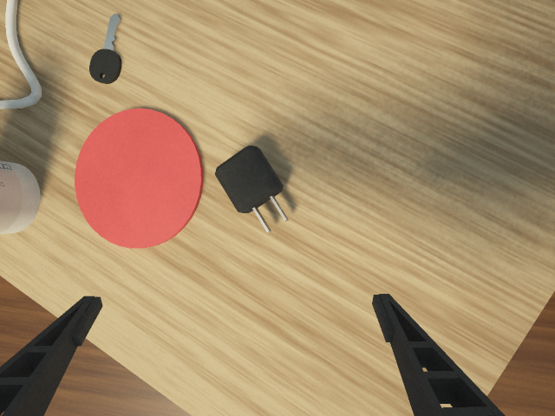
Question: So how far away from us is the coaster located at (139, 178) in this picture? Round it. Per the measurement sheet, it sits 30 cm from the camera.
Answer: The distance from the camera to the coaster located at (139, 178) is 30 cm.

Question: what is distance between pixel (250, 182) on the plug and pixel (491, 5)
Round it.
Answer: A string stretched from pixel (250, 182) on the plug to pixel (491, 5) would measure 21 cm.

